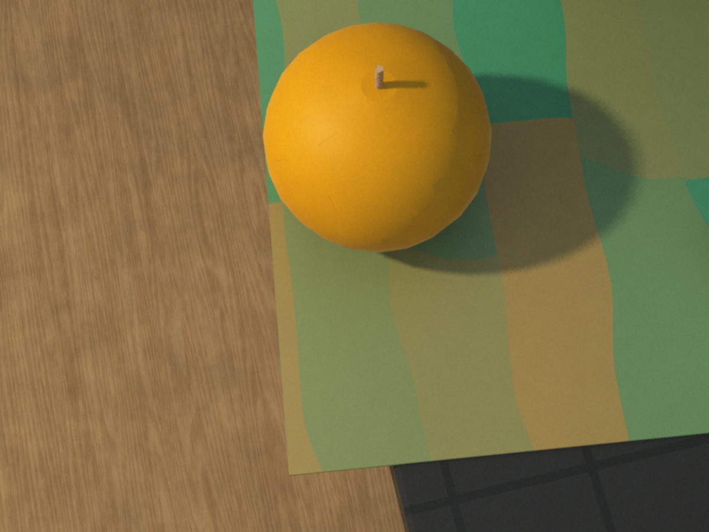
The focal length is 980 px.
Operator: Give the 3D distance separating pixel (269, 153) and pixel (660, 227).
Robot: 14.8 centimeters
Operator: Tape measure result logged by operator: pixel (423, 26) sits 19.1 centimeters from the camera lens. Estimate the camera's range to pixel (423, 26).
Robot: 19.1 centimeters
